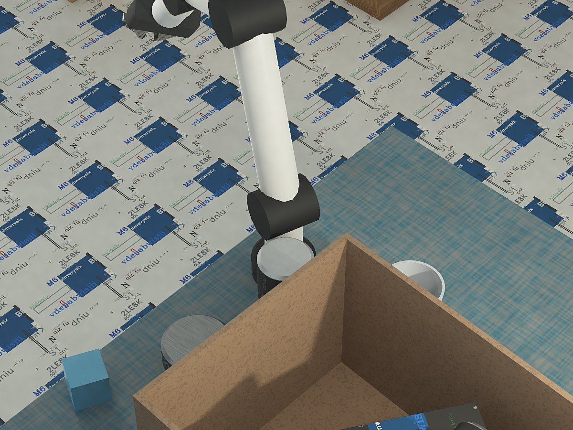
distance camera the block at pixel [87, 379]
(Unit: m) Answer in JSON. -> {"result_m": 1.58}
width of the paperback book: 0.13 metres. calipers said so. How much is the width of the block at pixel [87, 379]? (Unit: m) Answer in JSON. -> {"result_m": 0.05}
